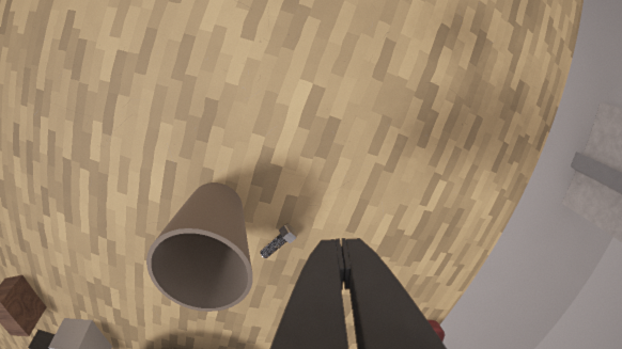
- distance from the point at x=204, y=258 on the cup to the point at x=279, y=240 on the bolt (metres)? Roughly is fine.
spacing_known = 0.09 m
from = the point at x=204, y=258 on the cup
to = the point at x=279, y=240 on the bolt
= 0.09
